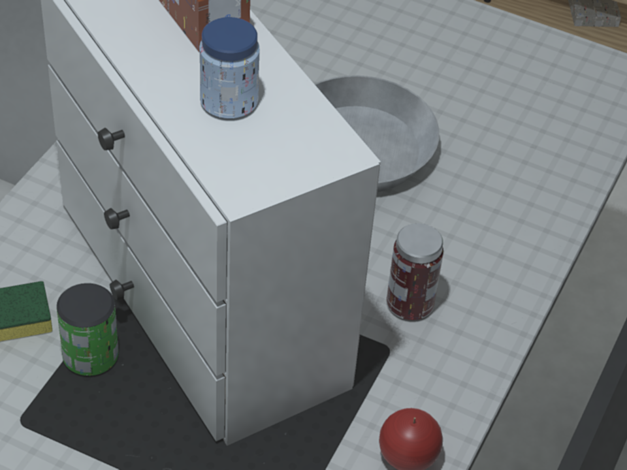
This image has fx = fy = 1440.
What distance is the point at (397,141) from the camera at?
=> 2.24 meters
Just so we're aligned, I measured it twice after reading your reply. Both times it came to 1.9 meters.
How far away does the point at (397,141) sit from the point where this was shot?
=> 1.9 meters
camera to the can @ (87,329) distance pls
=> 1.55 meters
